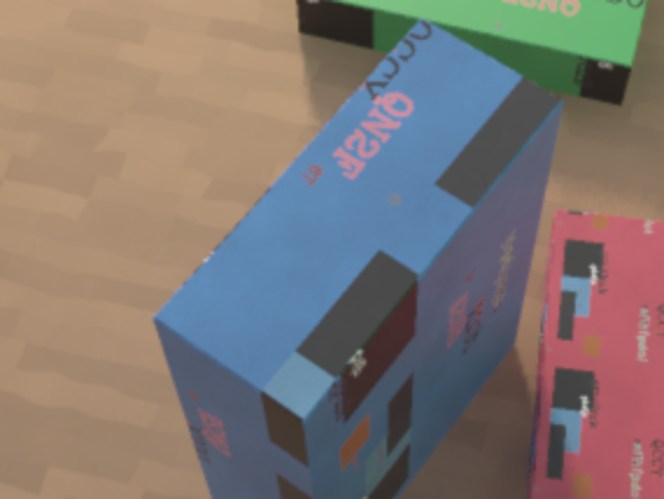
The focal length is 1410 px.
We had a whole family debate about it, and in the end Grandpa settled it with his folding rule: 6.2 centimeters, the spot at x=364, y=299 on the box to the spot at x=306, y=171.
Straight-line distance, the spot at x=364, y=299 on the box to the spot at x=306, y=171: 6.2 centimeters.
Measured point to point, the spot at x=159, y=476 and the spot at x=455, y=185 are 28.5 centimeters apart.
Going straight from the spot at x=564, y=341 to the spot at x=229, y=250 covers 25.8 centimeters.
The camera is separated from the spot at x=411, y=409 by 65.5 centimeters.
